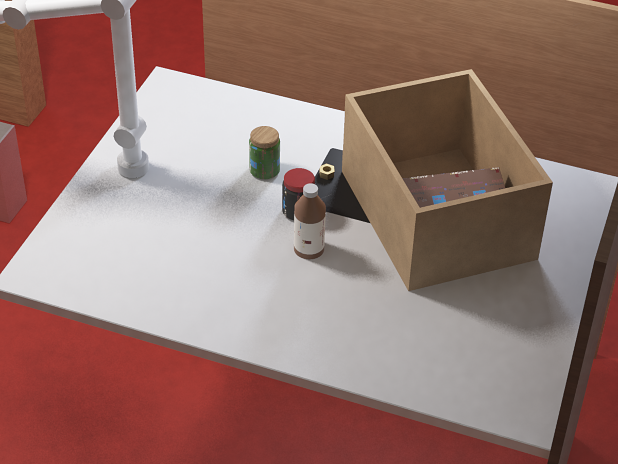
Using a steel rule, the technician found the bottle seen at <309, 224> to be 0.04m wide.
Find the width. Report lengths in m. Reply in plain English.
The physical width of the bottle seen at <309, 224> comes out to 0.04m.
